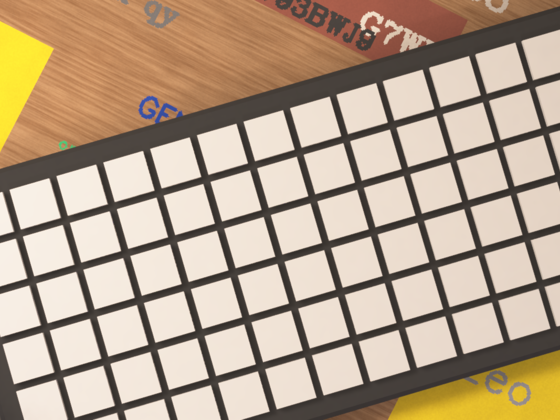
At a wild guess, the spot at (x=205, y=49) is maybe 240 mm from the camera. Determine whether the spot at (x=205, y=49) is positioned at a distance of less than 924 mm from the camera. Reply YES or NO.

YES

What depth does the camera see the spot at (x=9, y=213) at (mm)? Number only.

621

